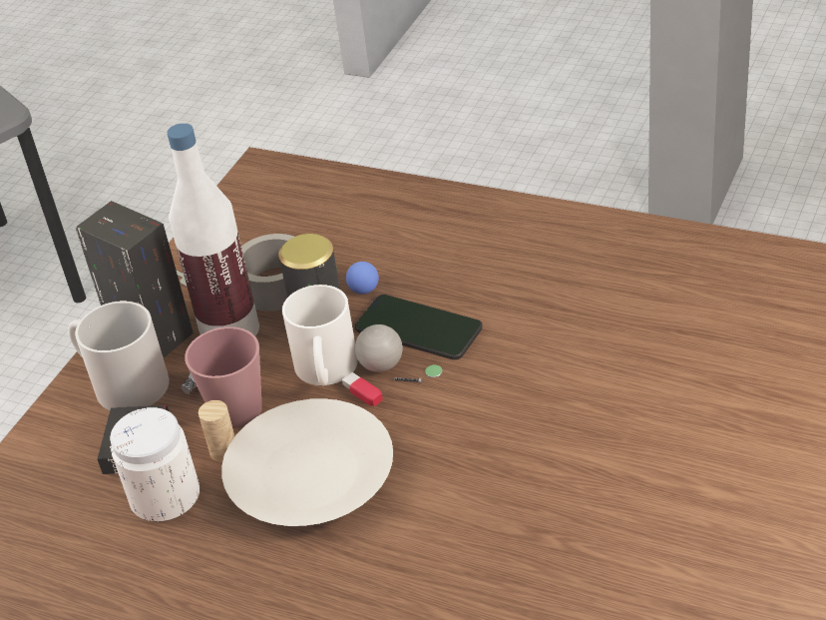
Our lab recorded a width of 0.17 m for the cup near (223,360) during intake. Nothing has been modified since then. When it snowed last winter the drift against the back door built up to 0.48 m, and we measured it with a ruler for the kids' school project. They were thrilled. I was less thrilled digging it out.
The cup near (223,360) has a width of 0.17 m.
